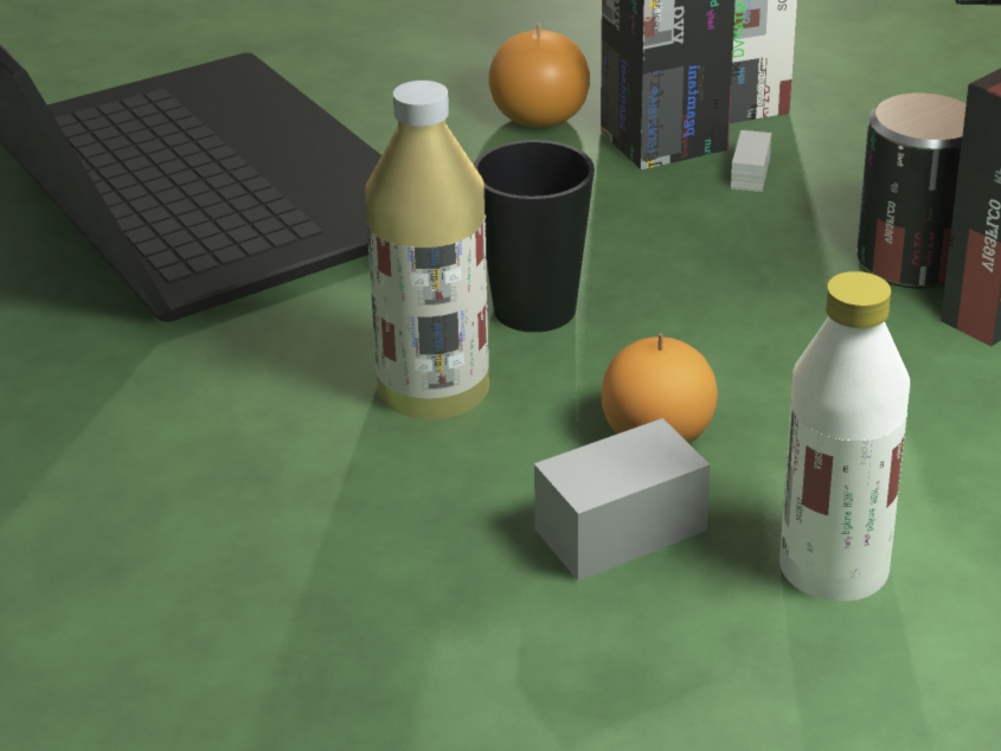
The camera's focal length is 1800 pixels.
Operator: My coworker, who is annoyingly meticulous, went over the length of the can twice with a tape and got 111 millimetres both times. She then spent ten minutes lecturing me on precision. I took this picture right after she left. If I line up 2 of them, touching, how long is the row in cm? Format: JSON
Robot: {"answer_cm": 22.2}
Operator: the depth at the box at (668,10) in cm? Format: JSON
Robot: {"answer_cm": 112.3}
